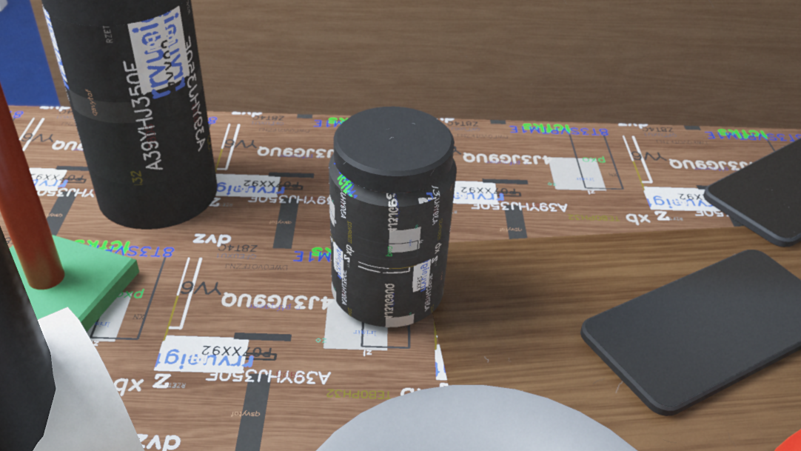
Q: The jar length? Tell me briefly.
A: It's 132 mm long.
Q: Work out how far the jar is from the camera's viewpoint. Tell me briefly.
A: 414 mm, roughly.
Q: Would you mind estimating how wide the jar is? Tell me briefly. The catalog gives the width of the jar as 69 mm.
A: 69 mm wide.
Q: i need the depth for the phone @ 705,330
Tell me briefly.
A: The camera is 476 mm from the phone @ 705,330.
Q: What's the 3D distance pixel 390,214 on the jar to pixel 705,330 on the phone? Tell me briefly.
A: 216 mm
